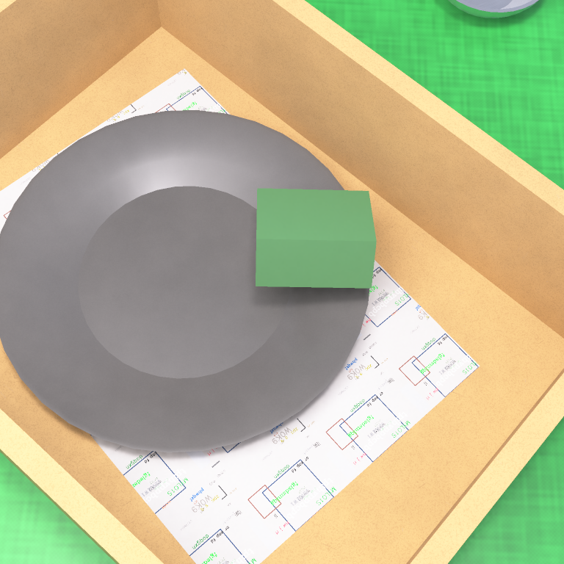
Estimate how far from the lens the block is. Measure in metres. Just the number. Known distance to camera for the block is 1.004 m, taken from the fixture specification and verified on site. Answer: 1.004
